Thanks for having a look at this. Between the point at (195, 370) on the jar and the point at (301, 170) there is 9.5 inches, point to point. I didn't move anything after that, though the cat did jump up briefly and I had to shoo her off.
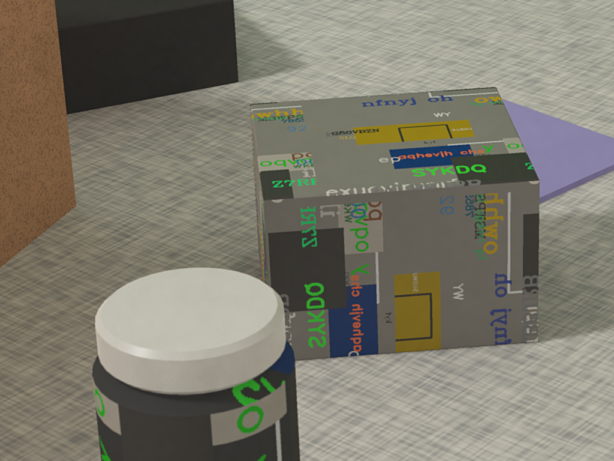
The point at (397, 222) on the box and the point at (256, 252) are 6 inches apart.
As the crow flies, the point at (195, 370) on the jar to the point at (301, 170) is 9.5 inches.
